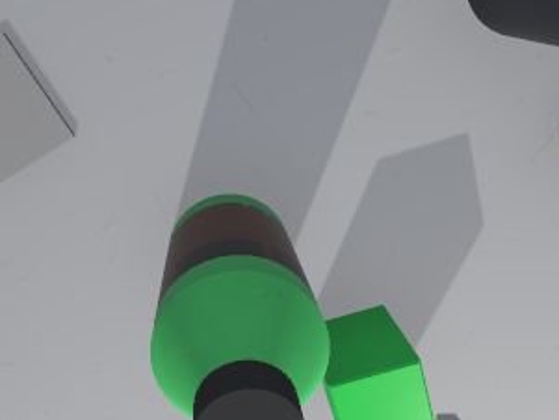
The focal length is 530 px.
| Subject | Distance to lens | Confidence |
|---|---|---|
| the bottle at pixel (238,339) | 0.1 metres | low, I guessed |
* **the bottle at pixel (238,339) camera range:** 0.155 metres.
